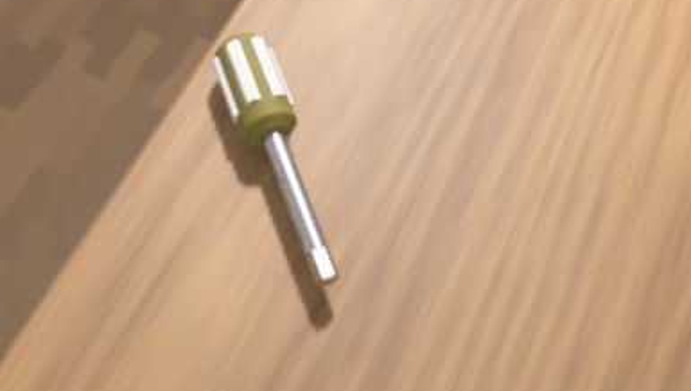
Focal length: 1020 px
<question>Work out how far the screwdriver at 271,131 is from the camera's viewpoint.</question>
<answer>The camera is separated from the screwdriver at 271,131 by 0.338m.</answer>
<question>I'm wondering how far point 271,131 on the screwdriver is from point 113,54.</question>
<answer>A string stretched from point 271,131 on the screwdriver to point 113,54 would measure 0.842m.</answer>
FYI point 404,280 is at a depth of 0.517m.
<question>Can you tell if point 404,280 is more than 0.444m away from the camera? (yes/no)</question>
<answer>yes</answer>
